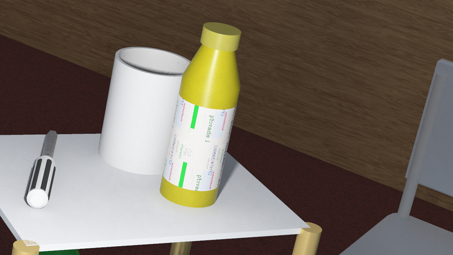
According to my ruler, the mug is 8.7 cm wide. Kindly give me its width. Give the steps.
Physical size = 8.7 cm, as given
No estimate is needed, so the answer is 8.7 cm.
